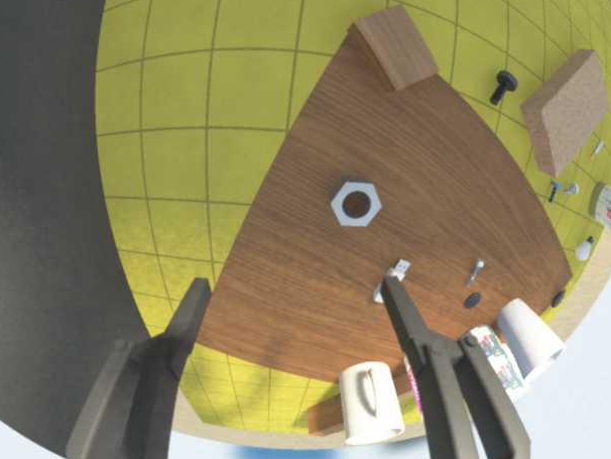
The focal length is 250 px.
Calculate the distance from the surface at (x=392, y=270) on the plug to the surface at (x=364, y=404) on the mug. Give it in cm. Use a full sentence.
As the crow flies, the surface at (x=392, y=270) on the plug to the surface at (x=364, y=404) on the mug is 17.6 centimetres.
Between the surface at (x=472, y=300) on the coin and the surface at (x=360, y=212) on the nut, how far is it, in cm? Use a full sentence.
The vector from the surface at (x=360, y=212) on the nut to the surface at (x=472, y=300) on the coin has a length of 19.9 centimetres.
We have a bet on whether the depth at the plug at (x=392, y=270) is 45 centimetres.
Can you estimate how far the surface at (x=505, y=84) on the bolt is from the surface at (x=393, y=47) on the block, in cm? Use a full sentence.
The distance from the surface at (x=393, y=47) on the block to the surface at (x=505, y=84) on the bolt is 10.5 centimetres.
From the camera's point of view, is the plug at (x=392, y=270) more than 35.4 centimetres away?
No.
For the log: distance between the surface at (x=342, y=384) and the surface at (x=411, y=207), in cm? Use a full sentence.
From the surface at (x=342, y=384) to the surface at (x=411, y=207) it is 25.2 centimetres.
